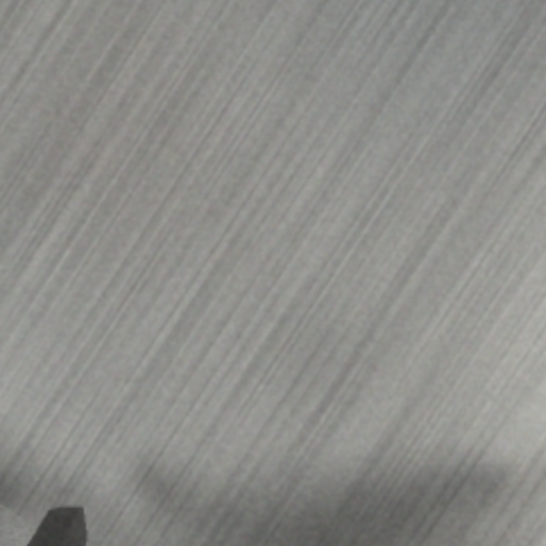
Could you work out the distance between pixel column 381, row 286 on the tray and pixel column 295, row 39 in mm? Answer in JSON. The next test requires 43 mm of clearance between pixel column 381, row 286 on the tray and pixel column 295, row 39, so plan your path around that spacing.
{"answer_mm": 50}

